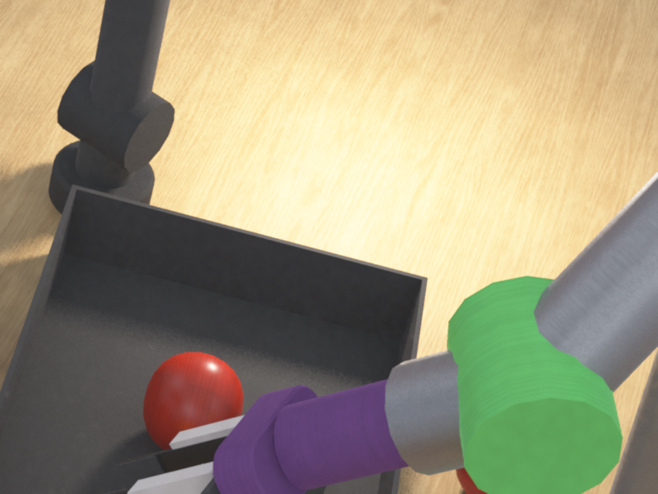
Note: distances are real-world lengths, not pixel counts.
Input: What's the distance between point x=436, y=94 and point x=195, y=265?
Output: about 0.4 m
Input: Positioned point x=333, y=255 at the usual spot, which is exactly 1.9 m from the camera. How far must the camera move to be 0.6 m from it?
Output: 1.3 m
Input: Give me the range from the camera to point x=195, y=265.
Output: about 1.9 m
